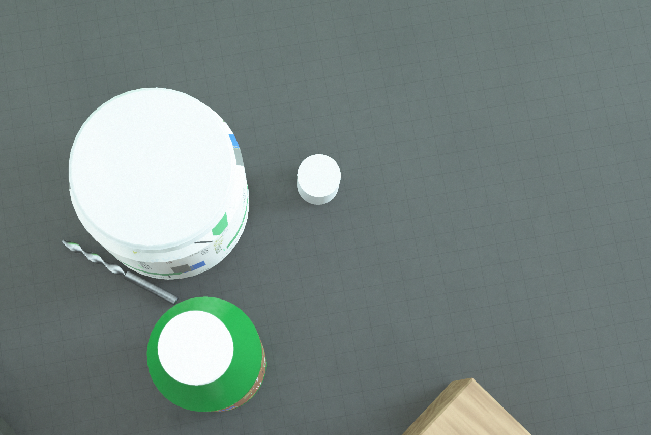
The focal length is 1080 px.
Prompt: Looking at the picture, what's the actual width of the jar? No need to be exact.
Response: Roughly 9 centimeters.

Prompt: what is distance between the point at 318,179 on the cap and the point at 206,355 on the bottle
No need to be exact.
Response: Roughly 18 centimeters.

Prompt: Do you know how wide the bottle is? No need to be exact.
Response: Roughly 5 centimeters.

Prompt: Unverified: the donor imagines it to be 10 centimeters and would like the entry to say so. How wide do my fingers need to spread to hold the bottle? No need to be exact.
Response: Roughly 5 centimeters.

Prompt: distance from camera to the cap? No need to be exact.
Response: Roughly 60 centimeters.

